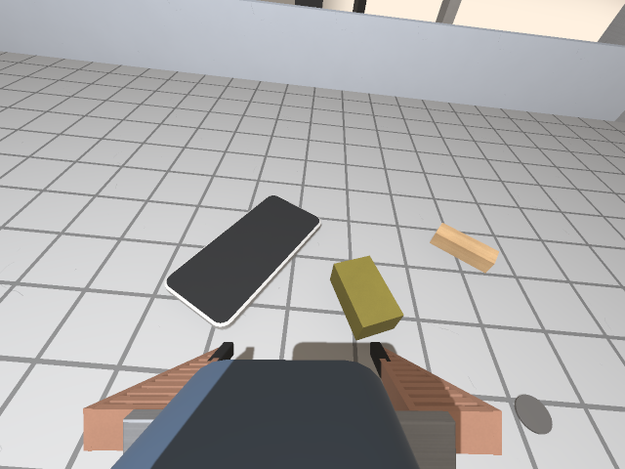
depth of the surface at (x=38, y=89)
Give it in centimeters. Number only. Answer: 44.1
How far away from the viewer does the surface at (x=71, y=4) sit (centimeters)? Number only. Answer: 50.3
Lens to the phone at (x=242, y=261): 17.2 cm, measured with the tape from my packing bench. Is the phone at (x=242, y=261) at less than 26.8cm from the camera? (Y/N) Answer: Y.
